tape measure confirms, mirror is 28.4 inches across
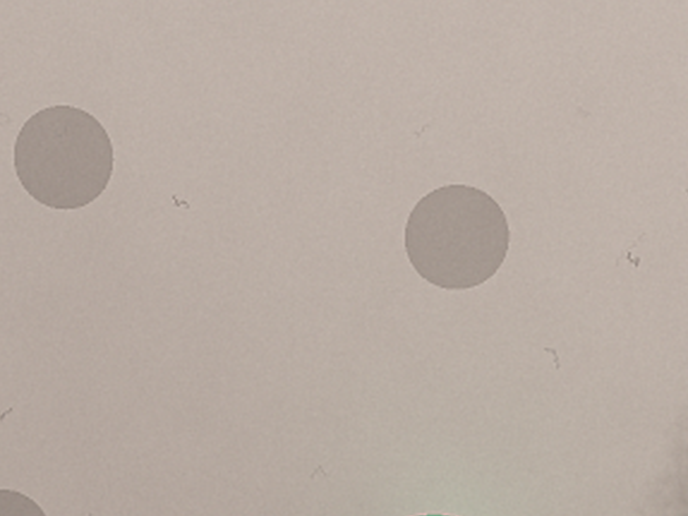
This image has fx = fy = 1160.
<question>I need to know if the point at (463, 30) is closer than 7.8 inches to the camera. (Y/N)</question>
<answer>Y</answer>
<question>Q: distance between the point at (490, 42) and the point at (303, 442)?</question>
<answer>The distance is about 2.4 inches.</answer>
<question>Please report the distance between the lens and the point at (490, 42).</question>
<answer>Close to 6.2 inches.</answer>
